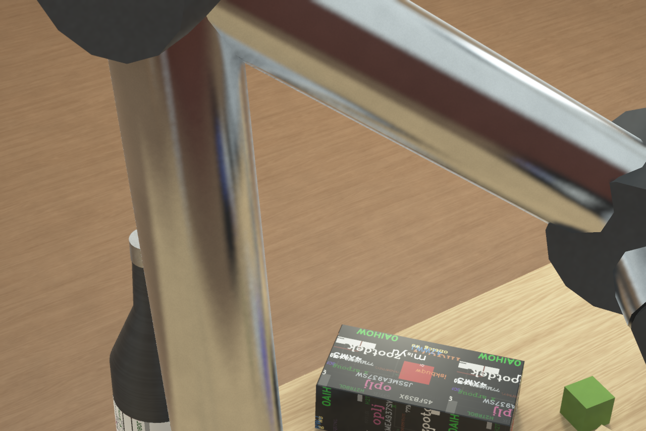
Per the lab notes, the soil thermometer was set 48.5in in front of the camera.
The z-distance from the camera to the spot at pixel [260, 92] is 116in.
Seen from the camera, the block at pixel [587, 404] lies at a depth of 44.6in.
